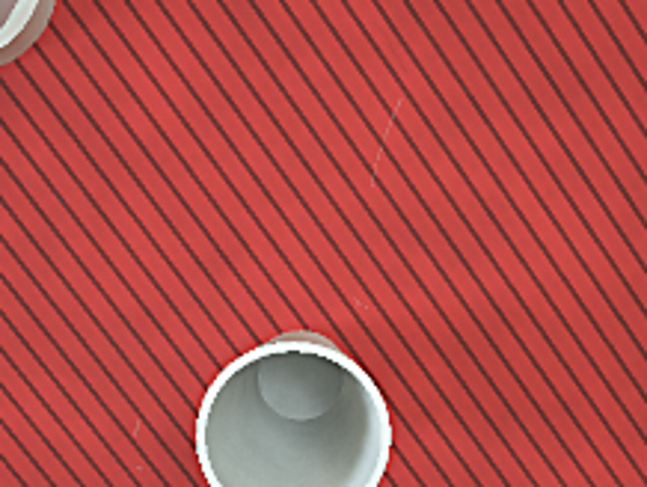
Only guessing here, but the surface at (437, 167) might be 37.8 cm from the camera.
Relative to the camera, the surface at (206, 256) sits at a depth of 34.7 cm.
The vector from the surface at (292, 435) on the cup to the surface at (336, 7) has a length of 20.7 cm.
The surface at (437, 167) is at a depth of 34.8 cm.
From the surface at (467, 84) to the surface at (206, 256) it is 15.4 cm.
